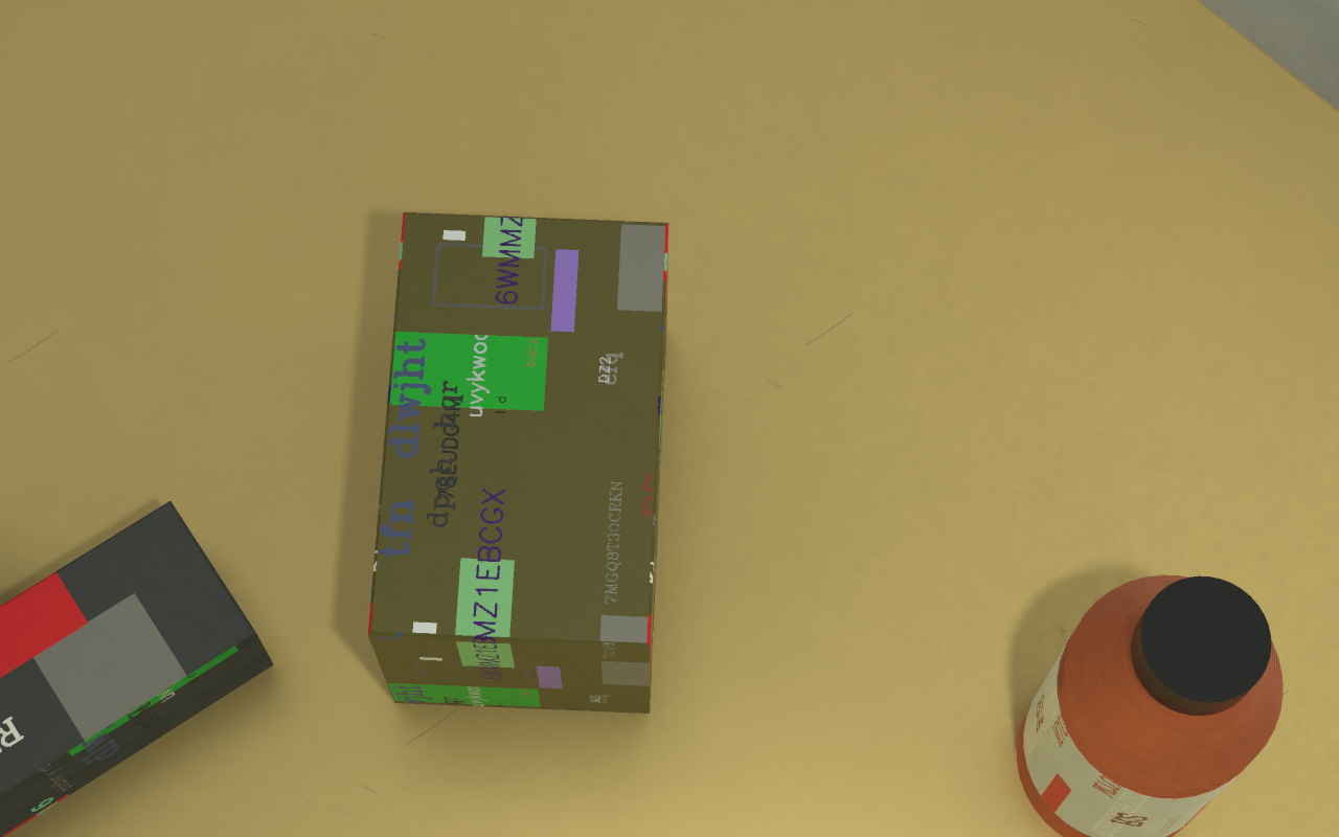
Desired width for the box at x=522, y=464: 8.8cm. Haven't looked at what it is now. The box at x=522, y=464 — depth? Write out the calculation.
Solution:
Physical size ≈ 7.1 cm
Edges: (383, 456), (660, 468)
Size in the image = √((660 − 383)² + (468 − 456)²) = 277 px
Focal length ≈ 2570 px
Depth = focal length × physical size ÷ size in the image = 2570 × 7.1 ÷ 277 = 65.9 cm
